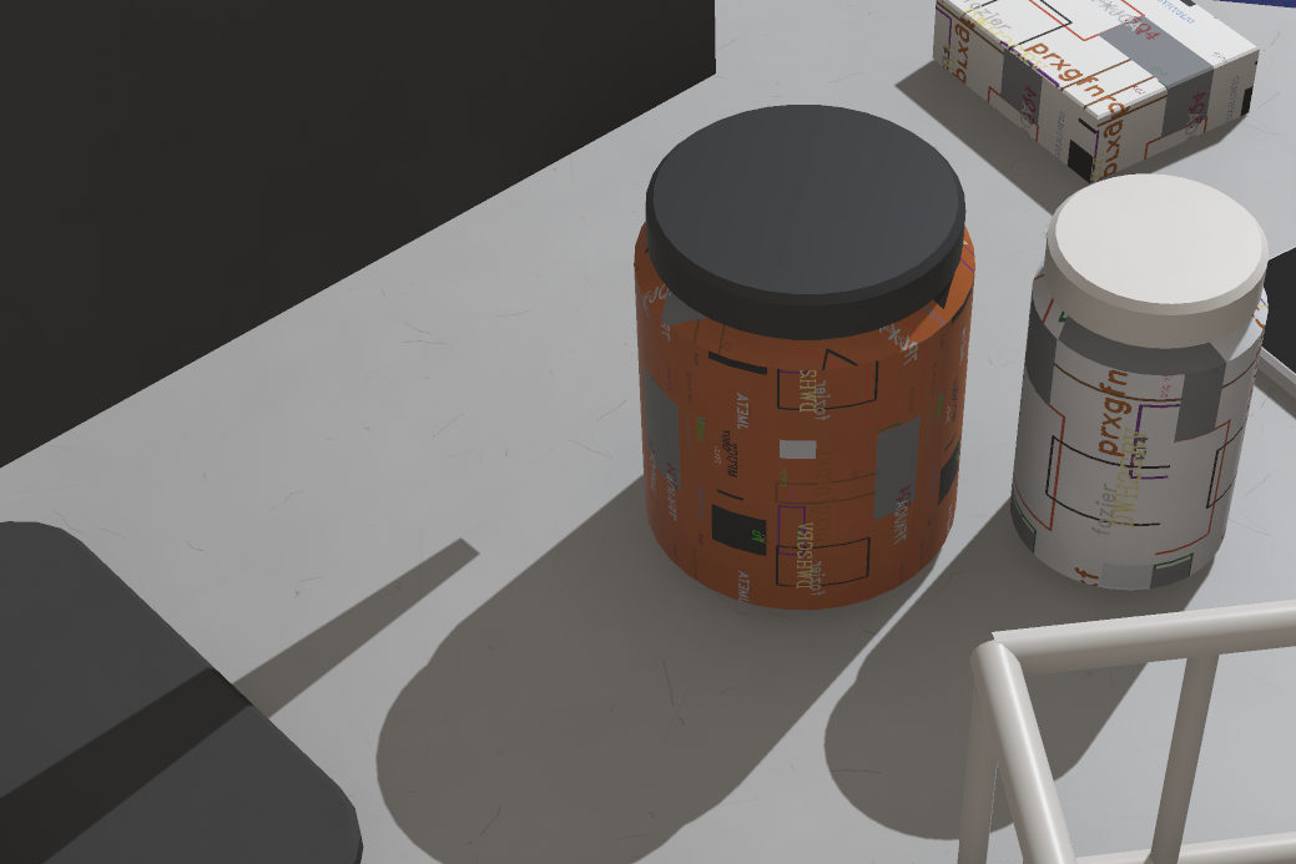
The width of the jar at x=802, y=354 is 8.5 cm.
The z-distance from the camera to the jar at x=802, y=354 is 59.9 cm.
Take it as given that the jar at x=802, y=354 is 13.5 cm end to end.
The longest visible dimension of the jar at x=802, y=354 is 13.5 cm.
